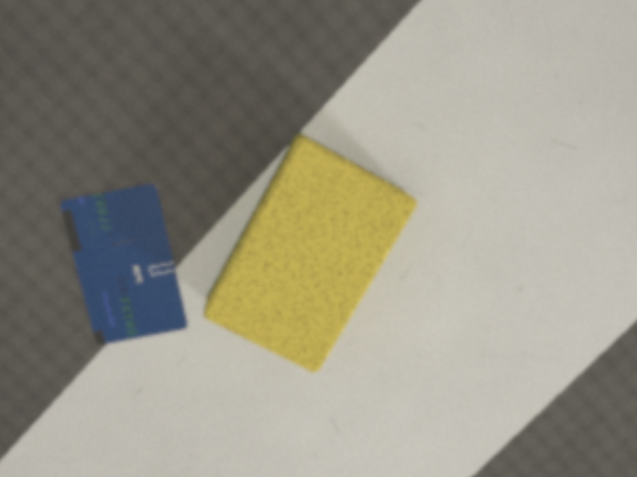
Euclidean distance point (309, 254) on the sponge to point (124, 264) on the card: 11cm
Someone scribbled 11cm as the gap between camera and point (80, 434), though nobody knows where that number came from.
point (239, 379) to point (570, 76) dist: 25cm
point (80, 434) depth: 44cm
